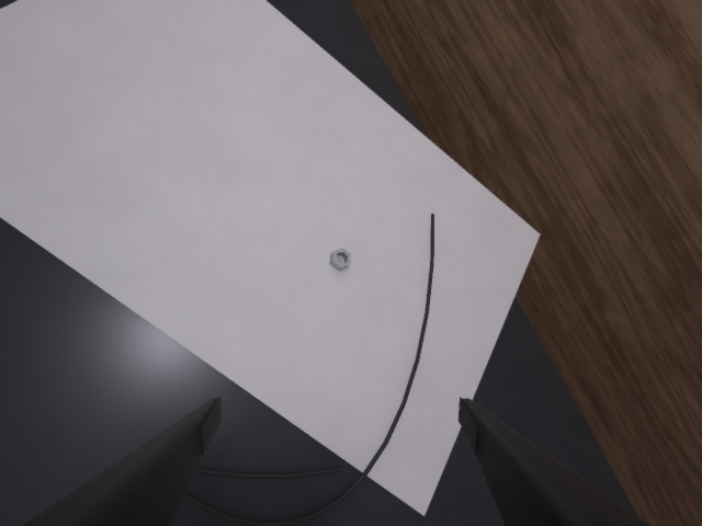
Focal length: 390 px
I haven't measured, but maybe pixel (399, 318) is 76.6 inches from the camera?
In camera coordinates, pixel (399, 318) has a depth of 16.4 inches.
